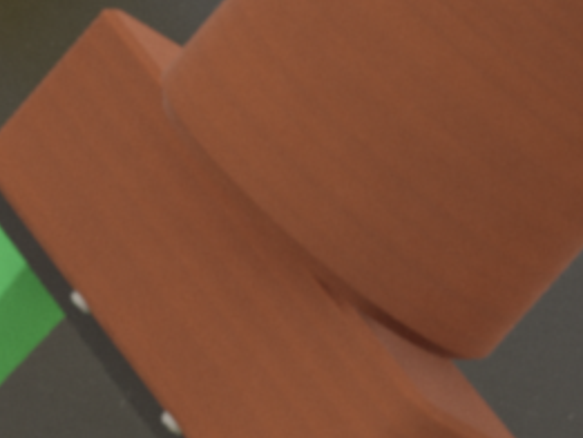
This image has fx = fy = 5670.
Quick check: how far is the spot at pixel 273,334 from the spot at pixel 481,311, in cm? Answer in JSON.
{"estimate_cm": 3.4}
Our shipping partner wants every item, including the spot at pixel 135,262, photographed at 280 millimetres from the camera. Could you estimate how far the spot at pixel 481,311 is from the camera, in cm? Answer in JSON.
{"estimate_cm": 92.8}
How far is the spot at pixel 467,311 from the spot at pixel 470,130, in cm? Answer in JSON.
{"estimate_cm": 3.4}
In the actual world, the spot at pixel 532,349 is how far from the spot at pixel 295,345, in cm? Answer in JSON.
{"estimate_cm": 314.6}
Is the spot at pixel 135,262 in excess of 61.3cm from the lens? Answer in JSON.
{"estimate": true}
